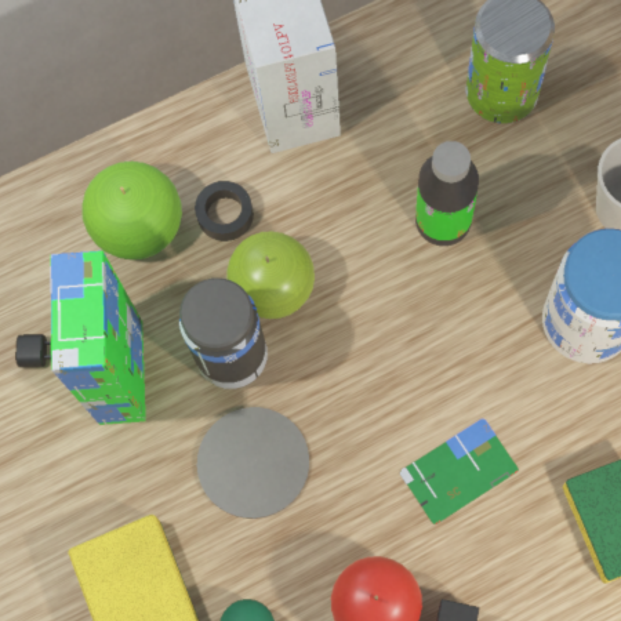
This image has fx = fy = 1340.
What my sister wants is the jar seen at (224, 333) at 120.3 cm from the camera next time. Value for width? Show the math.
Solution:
Depth ≈ 104.1 cm
Endpoints: (187, 347), (258, 319)
Apparent size = √((258 - 187)² + (347 - 319)²) = 76 px
Real size = depth × apparent size / focal length = 104.1 × 76 / 1340 = 5.9 cm
